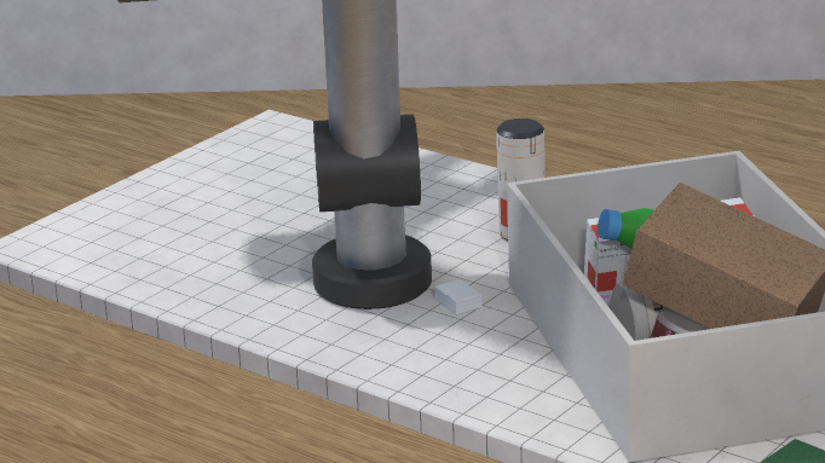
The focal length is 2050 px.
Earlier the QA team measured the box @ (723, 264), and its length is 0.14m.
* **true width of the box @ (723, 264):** 0.09m
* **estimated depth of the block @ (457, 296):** 1.65m
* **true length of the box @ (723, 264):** 0.14m
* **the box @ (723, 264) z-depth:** 1.45m
